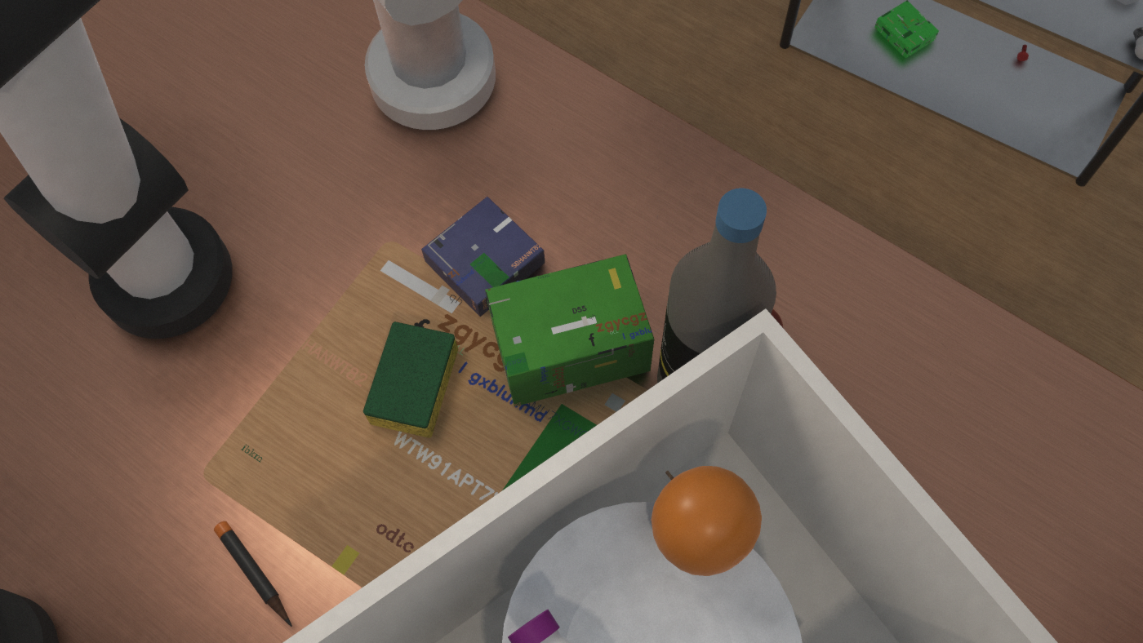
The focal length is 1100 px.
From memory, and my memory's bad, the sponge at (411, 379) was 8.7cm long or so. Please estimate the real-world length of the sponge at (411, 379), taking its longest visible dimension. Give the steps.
Depth ≈ 93.2 cm
Endpoints: (395, 429), (426, 328)
Apparent size = √((426 − 395)² + (429 − 328)²) = 106 px
Actual size = depth × apparent size ÷ focal length = 93.2 × 106 ÷ 1100 = 9.0 cm
